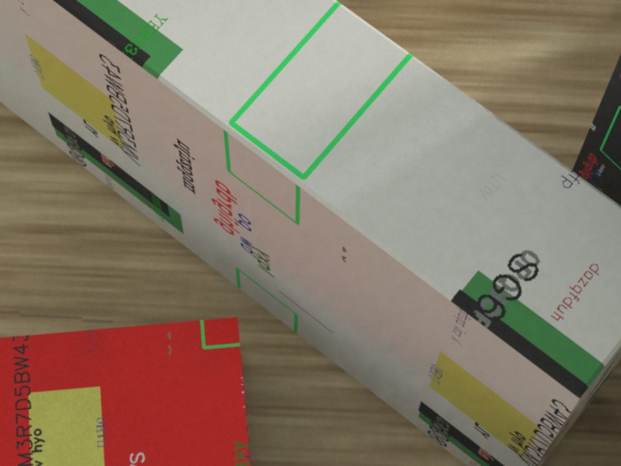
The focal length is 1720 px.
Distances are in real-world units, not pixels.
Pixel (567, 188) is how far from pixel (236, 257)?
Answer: 102 millimeters.
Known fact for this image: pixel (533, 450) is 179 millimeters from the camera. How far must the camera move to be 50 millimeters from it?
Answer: 129 millimeters.
